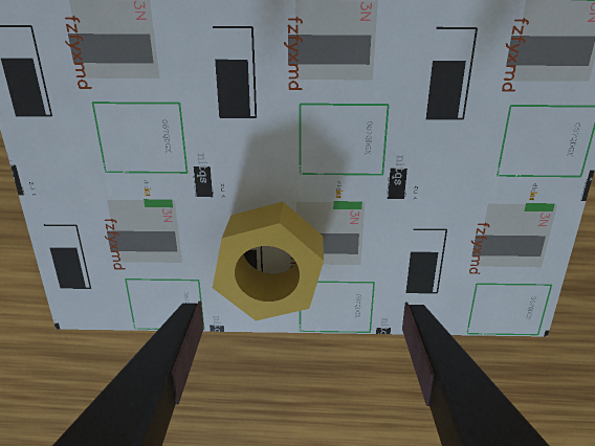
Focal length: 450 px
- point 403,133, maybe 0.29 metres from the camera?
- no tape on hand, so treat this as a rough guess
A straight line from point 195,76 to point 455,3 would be 0.09 metres long.
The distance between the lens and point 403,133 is 0.17 metres.
